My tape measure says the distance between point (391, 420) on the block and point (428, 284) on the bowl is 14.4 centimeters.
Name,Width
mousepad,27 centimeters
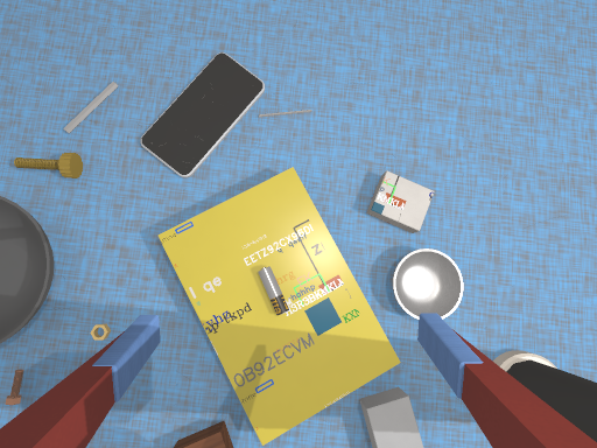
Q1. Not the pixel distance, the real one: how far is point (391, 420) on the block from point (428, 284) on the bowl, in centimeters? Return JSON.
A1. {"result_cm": 14.4}

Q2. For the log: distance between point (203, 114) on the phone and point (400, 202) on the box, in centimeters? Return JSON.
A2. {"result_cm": 23.9}

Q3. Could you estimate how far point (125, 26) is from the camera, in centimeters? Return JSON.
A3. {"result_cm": 43}

